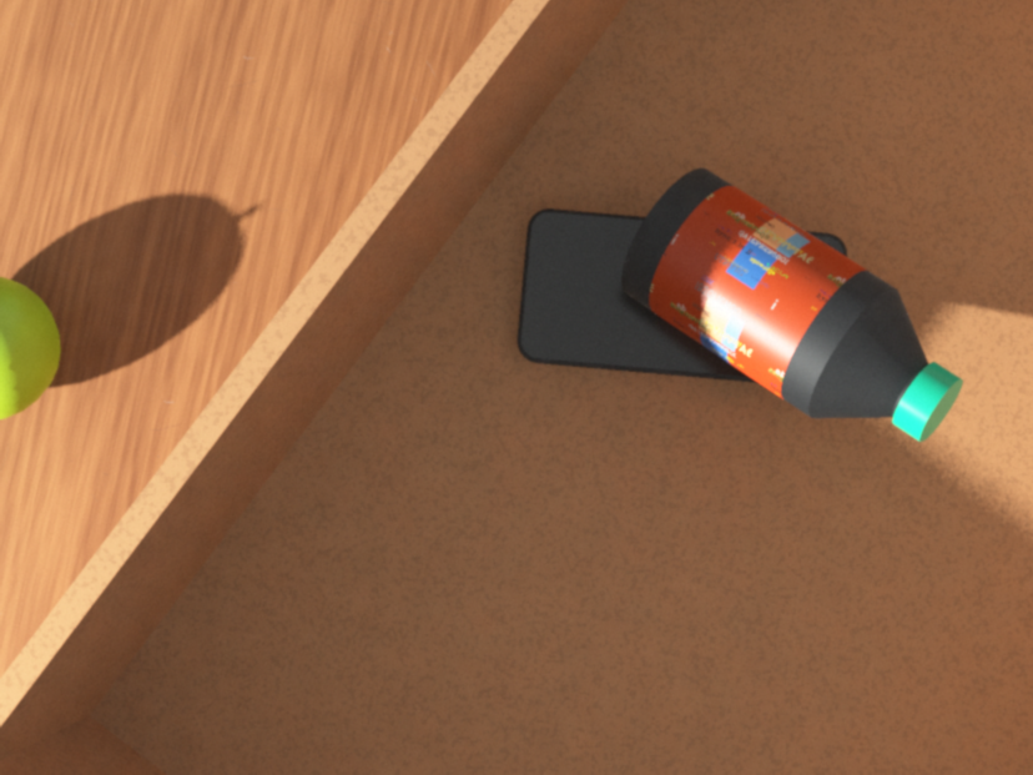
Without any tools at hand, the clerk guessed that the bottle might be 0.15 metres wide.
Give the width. Just about 0.061 metres.
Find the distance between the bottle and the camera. Around 0.738 metres.
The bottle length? Somewhere around 0.144 metres.
